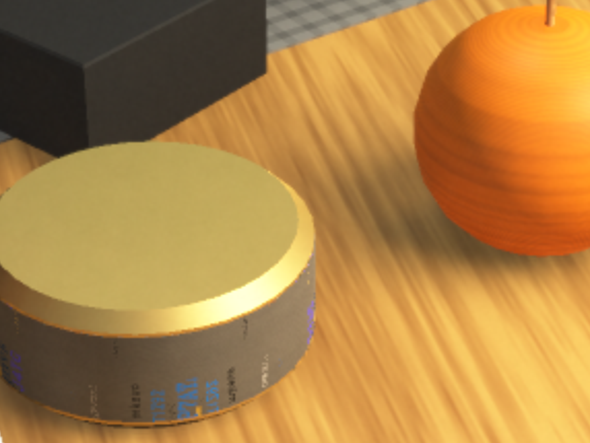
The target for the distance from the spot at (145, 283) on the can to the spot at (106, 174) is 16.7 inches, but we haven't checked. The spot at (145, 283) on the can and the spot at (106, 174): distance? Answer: around 2 inches
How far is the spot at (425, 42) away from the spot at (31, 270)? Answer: around 8.3 inches
